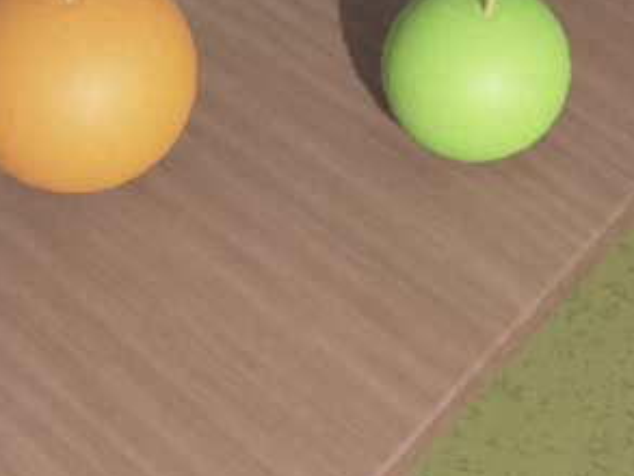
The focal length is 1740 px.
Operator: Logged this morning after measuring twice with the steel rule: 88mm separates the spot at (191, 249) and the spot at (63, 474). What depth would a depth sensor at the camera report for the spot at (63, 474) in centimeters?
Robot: 52.4 cm
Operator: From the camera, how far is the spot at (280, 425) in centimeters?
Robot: 53.7 cm
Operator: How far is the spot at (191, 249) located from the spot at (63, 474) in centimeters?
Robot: 8.8 cm
